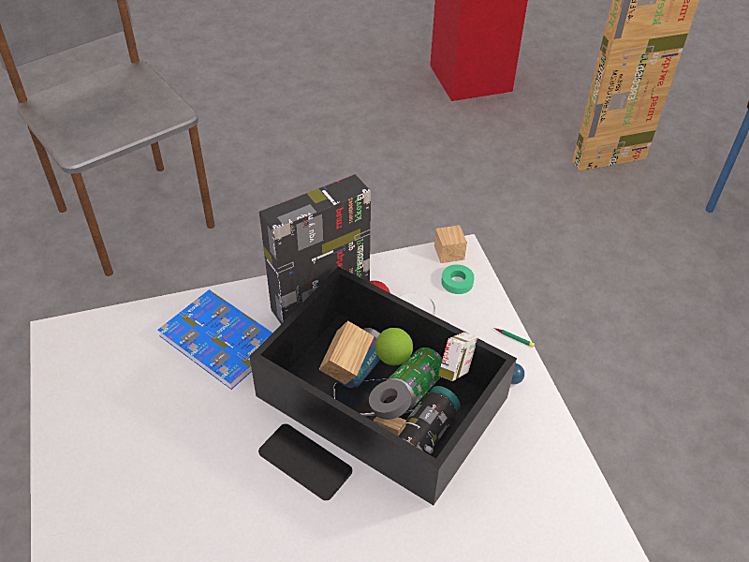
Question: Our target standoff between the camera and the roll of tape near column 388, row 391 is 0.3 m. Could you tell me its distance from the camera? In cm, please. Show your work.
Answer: Real span ≈ 6.7 cm
Edge pixels: (372, 408), (408, 390)
Span in the image = sqrt((408 - 372)^2 + (408 - 390)^2) = 40 px
Focal length ≈ 800 px
Distance from the camera = focal length * real span / span in the image = 800 * 6.7 / 40 = 134.0 cm
